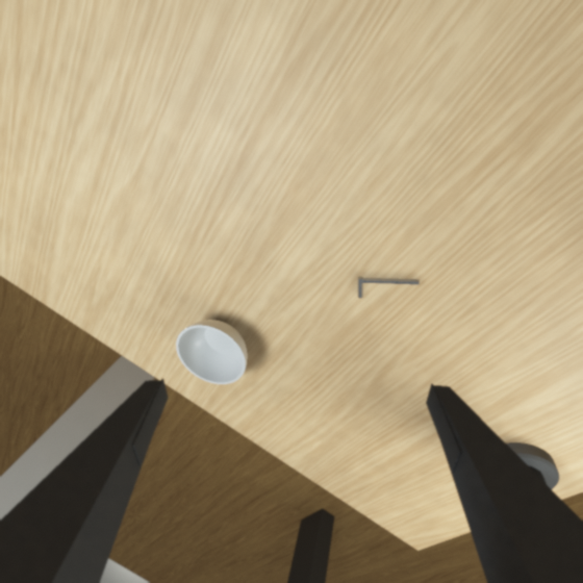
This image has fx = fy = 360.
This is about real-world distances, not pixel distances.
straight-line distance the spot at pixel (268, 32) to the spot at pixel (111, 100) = 18.5 centimetres
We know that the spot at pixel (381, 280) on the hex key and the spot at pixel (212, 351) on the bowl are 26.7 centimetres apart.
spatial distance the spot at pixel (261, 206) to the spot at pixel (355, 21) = 18.7 centimetres
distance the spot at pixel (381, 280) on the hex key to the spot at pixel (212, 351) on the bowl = 26.7 centimetres
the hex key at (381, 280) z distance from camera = 40.3 centimetres
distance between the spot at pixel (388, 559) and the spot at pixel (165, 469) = 158.7 centimetres
